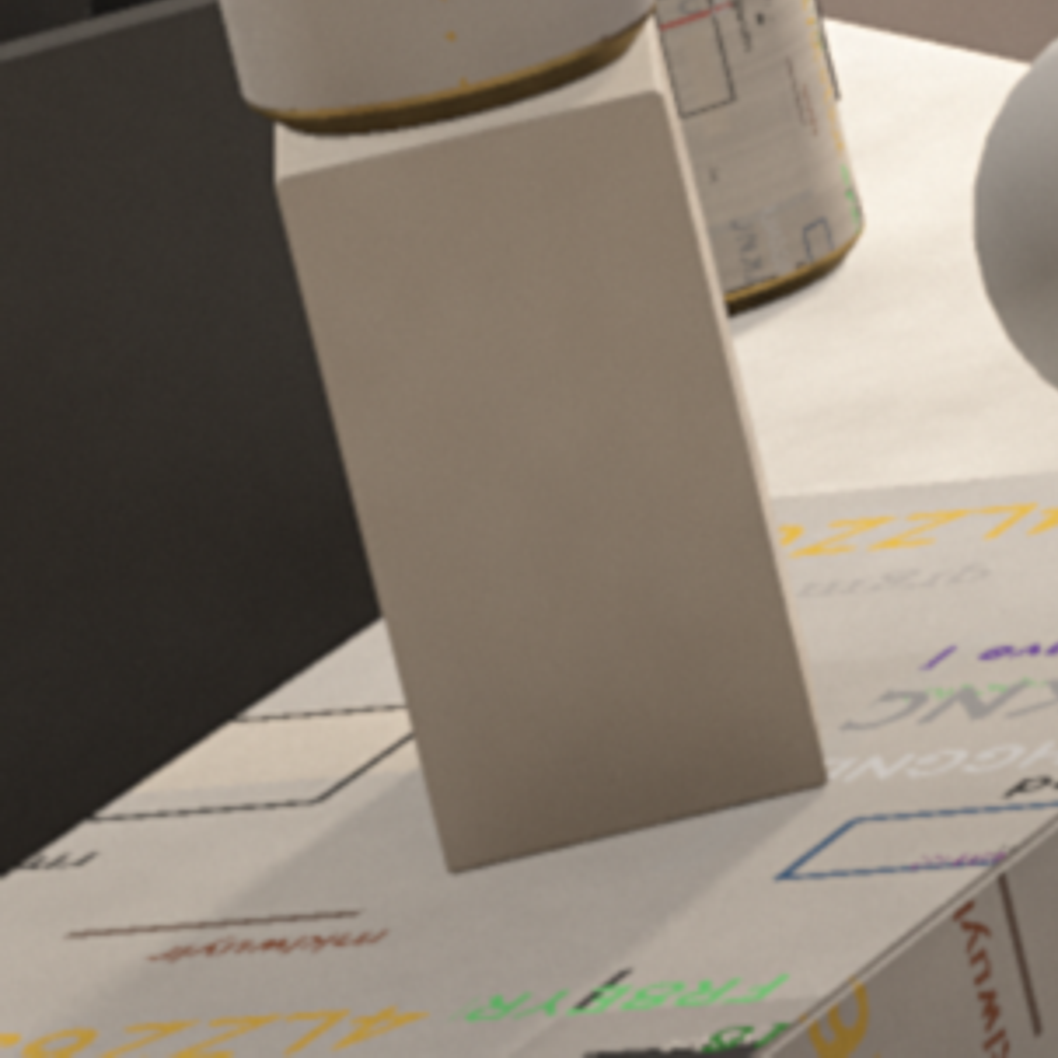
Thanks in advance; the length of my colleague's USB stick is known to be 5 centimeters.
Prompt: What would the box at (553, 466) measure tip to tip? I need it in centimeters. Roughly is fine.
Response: approximately 9 centimeters

